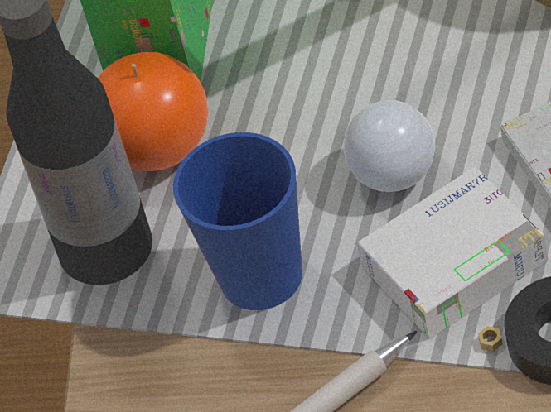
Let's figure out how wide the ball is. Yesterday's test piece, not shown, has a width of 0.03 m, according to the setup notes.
0.06 m

